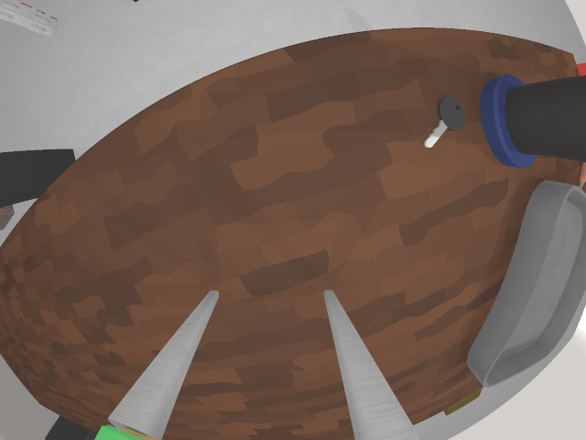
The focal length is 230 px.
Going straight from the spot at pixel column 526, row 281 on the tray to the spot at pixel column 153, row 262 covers 362 mm.
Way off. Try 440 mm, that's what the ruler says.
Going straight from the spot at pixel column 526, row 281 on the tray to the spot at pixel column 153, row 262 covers 440 mm.
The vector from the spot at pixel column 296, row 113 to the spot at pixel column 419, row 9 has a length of 1818 mm.
